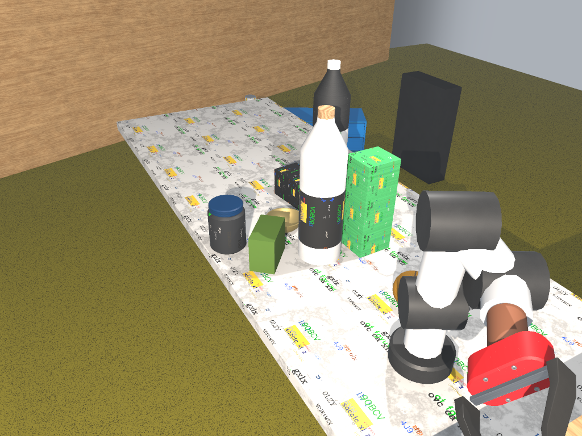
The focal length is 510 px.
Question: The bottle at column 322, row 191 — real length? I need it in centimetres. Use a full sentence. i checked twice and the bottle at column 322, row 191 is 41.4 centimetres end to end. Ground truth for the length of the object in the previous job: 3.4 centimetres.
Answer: The span of the bottle at column 322, row 191 along its longest direction is 41.4 centimetres.

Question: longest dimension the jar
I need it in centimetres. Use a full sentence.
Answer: The span of the jar along its longest direction is 15.7 centimetres.

